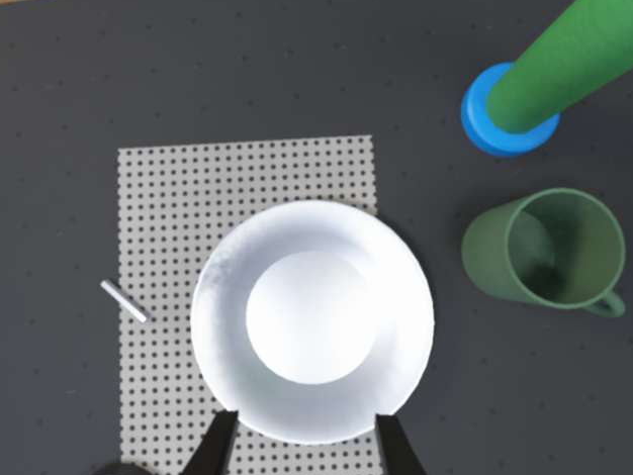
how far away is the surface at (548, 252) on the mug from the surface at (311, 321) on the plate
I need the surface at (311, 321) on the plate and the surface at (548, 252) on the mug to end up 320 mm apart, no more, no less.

241 mm or so.

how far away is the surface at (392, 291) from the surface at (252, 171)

That's roughly 183 mm.

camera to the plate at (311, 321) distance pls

Depth: 378 mm.

